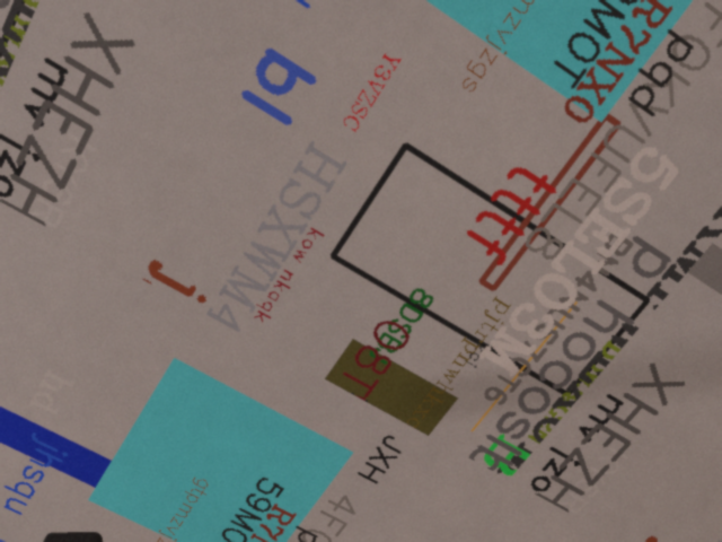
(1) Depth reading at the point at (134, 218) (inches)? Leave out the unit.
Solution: 5.1
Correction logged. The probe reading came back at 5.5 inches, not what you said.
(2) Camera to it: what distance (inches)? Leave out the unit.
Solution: 5.5
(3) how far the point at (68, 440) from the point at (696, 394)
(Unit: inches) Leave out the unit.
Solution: 5.6
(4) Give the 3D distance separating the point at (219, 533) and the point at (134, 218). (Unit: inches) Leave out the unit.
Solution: 3.1
